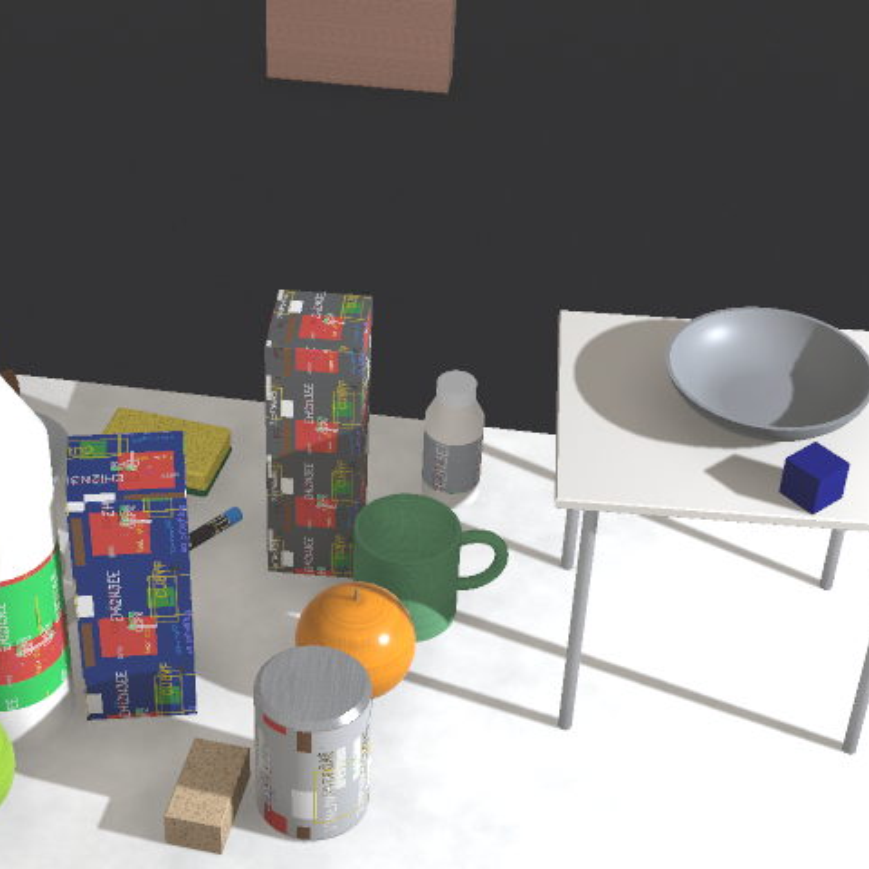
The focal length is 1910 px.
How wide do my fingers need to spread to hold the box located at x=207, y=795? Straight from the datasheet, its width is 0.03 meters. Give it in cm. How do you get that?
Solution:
Real span ≈ 3.0 cm (from the question)
There's nothing to calculate: the width is 3.0 cm.
